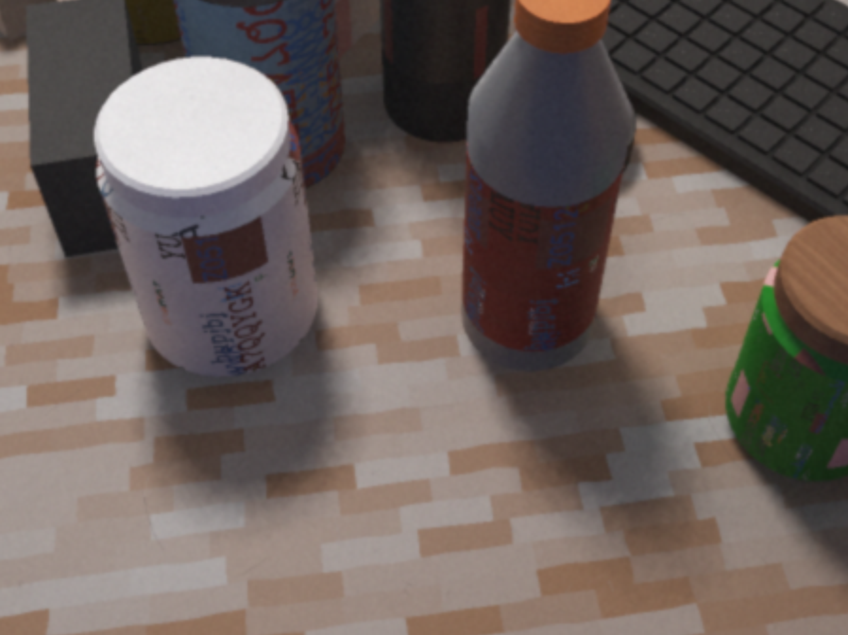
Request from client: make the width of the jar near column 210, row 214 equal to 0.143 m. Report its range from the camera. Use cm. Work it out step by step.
Real size ≈ 6.9 cm
Edge pixels: (120, 245), (303, 187)
Size in pixels = √((303 − 120)² + (245 − 187)²) = 192 px
Focal length ≈ 1220 px
Distance from the camera = focal length × real size ÷ size in pixels = 1220 × 6.9 ÷ 192 = 43.8 cm
